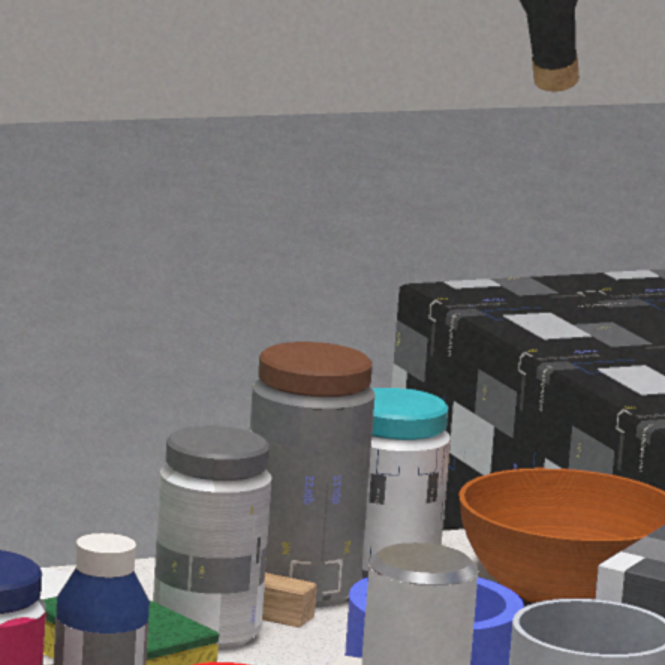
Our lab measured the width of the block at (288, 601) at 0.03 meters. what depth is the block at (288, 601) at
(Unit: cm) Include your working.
True size = 3.0 cm, as given
Edges: (264, 596), (315, 607)
Apparent size = sqrt((315 - 264)^2 + (607 - 596)^2) = 52 px
Focal length: about 3690 px
Depth = focal length * true size / apparent size = 3690 * 3.0 / 52 = 212.9 cm
